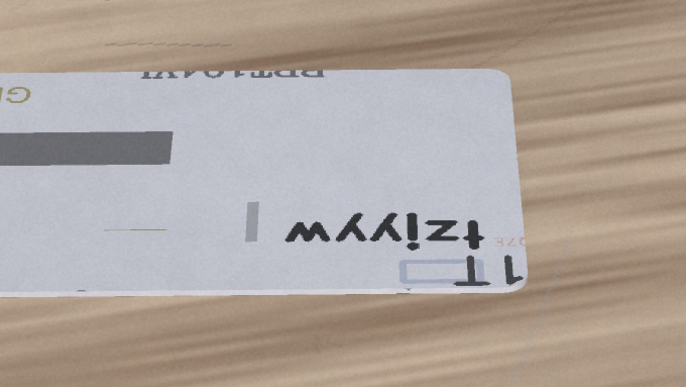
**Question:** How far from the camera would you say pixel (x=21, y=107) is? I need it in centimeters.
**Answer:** 39.5 cm

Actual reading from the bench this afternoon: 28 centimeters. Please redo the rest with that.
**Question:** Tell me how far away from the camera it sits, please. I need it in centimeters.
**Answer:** 28 cm

